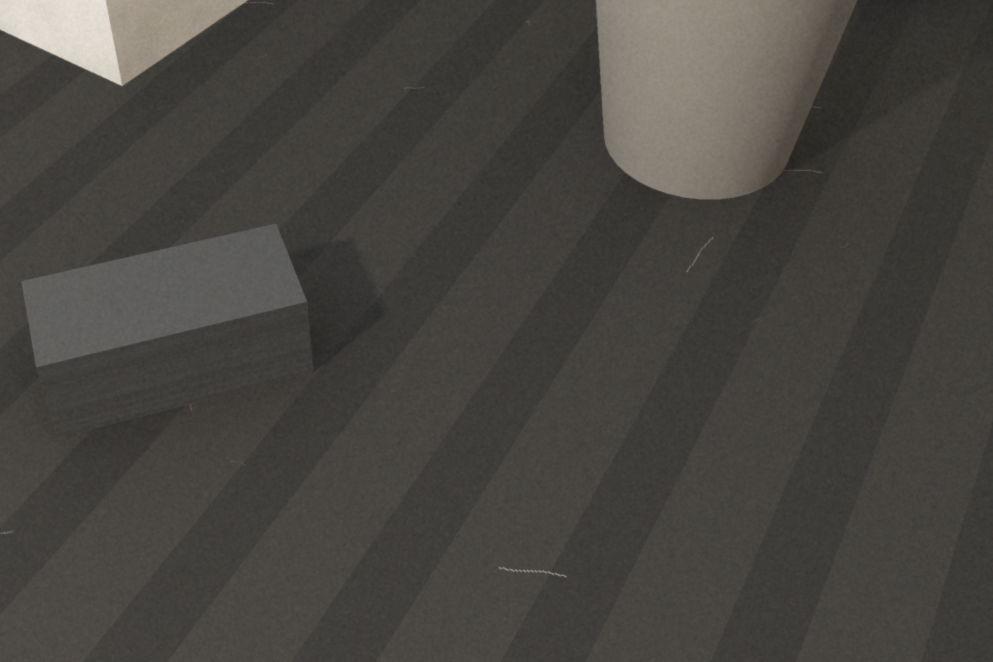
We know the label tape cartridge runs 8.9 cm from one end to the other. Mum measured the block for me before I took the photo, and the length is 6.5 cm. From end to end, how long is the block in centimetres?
6.5 cm.
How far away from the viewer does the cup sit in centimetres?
About 33.4 cm.
